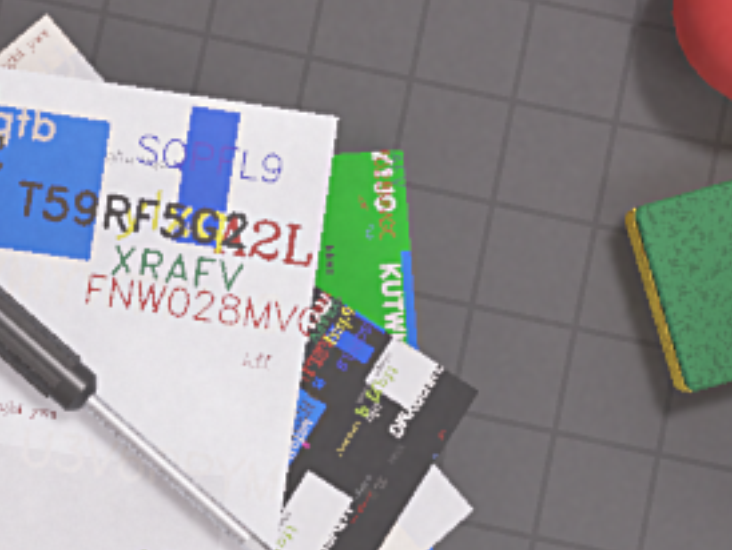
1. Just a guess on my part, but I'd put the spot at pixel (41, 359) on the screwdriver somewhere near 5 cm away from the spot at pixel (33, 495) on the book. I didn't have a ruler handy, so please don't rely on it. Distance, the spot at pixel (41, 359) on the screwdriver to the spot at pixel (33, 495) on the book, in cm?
4.5
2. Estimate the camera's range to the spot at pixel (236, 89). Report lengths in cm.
78.7
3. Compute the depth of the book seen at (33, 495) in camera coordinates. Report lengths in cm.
69.5
